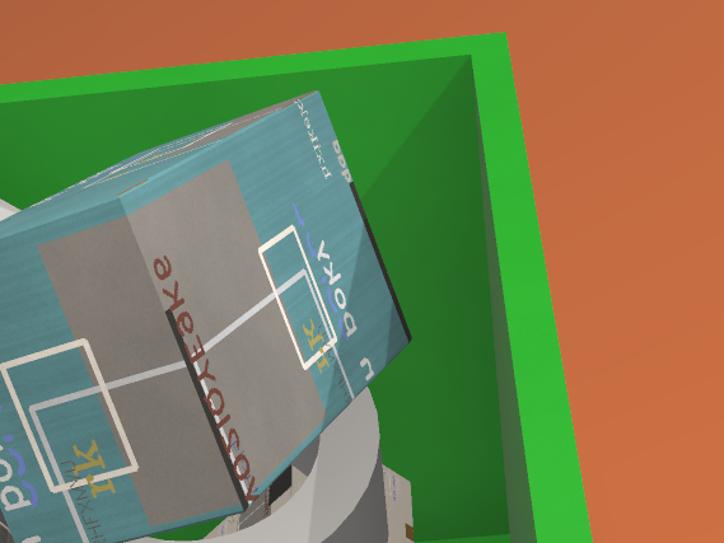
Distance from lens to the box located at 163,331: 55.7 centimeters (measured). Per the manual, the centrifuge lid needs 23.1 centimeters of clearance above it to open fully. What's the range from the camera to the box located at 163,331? No need to estimate: it's 55.7 centimeters.
